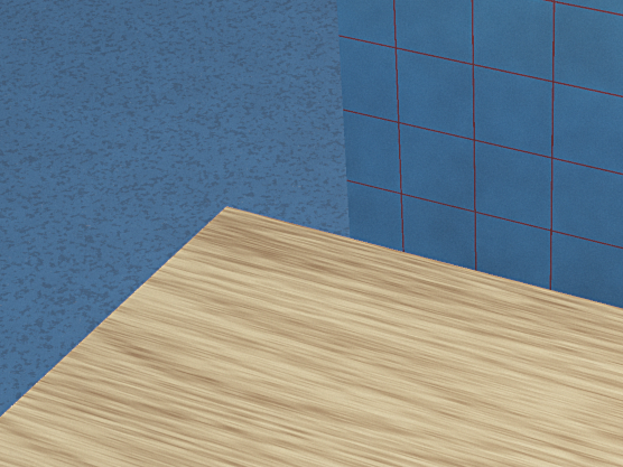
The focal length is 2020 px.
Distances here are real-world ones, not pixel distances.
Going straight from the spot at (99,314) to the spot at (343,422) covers 145.1 cm.
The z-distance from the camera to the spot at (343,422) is 84.6 cm.
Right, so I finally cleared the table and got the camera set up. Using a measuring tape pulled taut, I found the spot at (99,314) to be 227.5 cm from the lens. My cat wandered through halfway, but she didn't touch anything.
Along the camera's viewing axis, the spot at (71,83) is 273.6 cm out.
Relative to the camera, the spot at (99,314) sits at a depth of 227.5 cm.
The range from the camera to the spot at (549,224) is 107.9 cm.
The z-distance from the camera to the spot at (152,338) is 90.5 cm.
